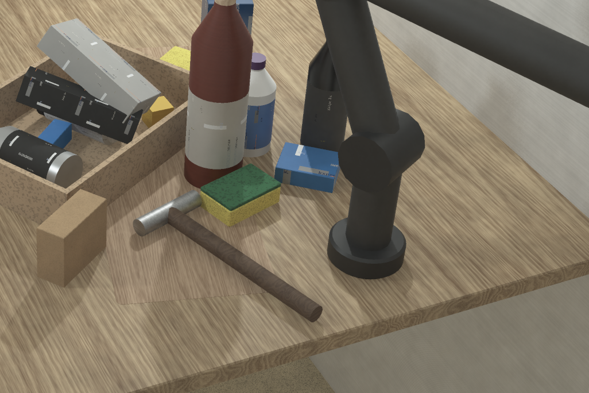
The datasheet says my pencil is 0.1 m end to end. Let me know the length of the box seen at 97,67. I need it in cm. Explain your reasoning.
Distance ≈ 197.7 cm
Edges: (50, 26), (146, 111)
Size in the image = √((146 - 50)² + (111 - 26)²) = 128 px
Focal length ≈ 1320 px
Real size = distance · size in the image / focal length = 197.7 · 128 / 1320 = 19.2 cm
